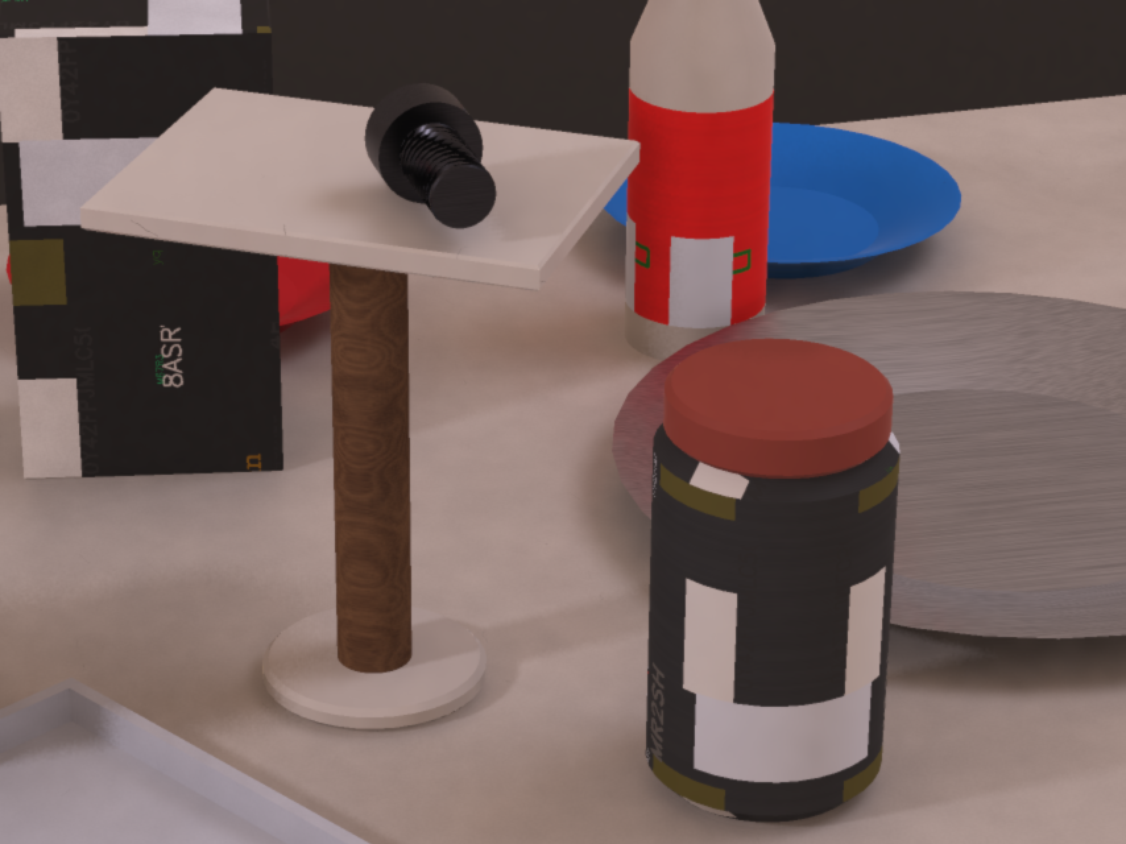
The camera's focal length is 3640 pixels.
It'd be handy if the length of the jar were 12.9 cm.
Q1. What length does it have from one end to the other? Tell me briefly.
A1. About 14.1 cm, I think.

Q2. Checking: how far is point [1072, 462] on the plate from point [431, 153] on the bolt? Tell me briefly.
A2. Straight line: 34.7 cm.

